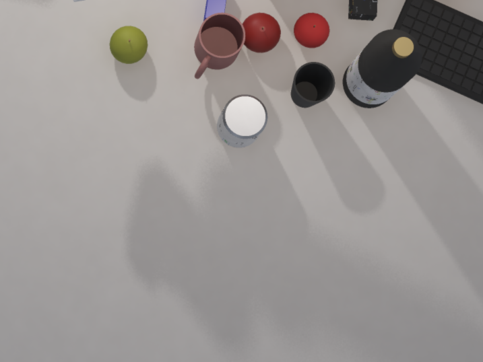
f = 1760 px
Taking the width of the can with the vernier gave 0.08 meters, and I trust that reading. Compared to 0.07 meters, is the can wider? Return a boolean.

True

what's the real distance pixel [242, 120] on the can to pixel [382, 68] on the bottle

Around 0.28 meters

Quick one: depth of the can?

Around 3.18 meters

